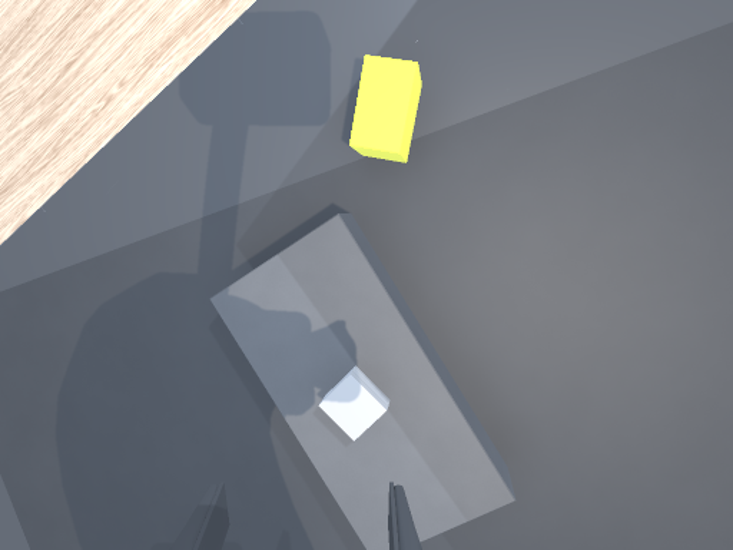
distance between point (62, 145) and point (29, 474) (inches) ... 53.1
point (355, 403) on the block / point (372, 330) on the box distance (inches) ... 1.8
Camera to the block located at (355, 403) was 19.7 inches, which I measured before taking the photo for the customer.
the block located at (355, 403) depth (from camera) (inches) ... 19.7
